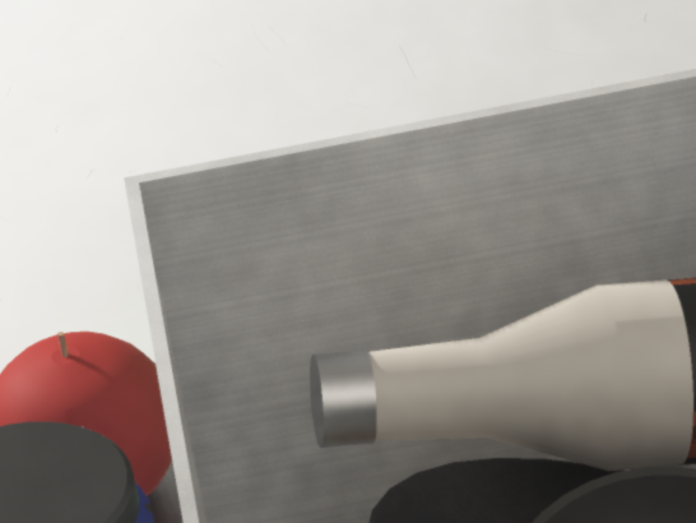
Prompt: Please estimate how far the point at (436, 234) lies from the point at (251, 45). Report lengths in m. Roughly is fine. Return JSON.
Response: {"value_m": 0.5}

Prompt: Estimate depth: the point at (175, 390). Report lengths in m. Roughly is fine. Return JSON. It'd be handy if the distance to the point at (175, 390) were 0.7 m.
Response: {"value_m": 1.3}

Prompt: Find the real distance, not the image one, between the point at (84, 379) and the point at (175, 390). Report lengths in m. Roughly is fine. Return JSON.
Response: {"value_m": 0.3}

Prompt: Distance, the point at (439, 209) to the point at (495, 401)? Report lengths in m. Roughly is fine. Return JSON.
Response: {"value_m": 0.1}

